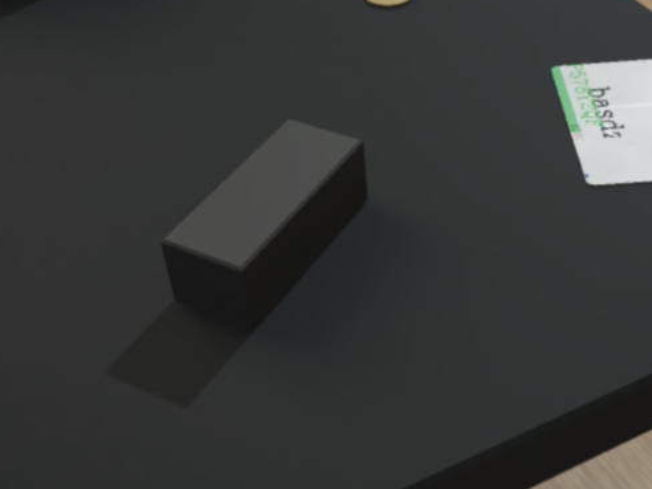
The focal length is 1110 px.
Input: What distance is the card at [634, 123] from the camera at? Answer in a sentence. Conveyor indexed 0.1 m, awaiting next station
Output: The card at [634, 123] has a depth from the camera of 0.452 m.
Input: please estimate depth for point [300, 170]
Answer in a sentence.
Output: Point [300, 170] is at a depth of 0.399 m.
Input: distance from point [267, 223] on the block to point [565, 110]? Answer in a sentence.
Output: Going straight from point [267, 223] on the block to point [565, 110] covers 0.156 m.
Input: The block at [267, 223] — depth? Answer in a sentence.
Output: The block at [267, 223] is at a depth of 0.378 m.
